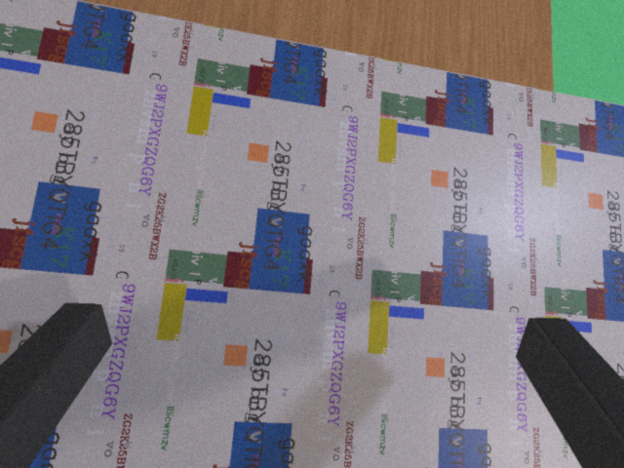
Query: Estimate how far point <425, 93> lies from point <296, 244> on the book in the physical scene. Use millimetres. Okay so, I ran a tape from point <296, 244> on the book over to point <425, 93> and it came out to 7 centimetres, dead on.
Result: 70 millimetres.
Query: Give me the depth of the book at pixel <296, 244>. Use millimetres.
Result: 119 millimetres.
